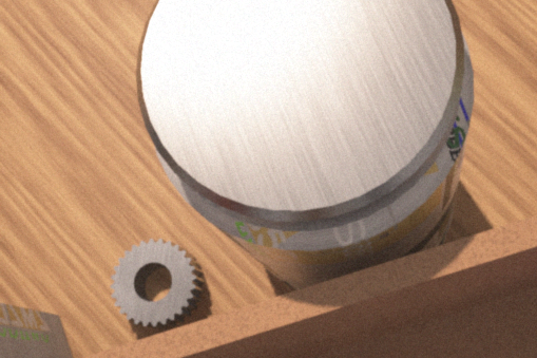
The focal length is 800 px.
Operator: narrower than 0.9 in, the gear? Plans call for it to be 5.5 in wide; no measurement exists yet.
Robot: No.
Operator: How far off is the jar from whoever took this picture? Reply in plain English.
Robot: 7 in.
